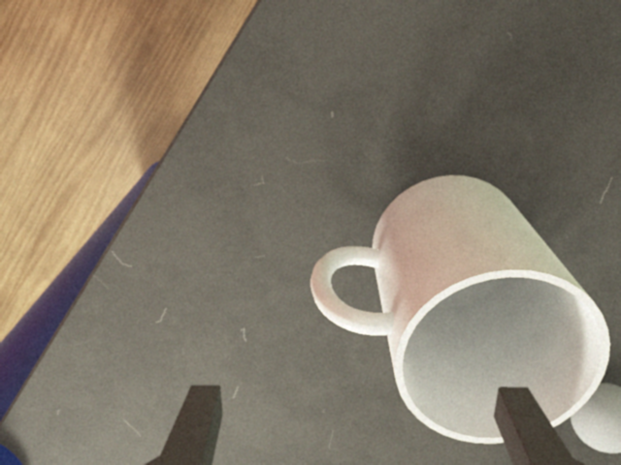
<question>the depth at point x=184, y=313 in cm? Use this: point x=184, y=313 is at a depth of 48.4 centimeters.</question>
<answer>48.4 centimeters.</answer>
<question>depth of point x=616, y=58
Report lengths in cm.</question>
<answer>About 39.5 centimeters.</answer>
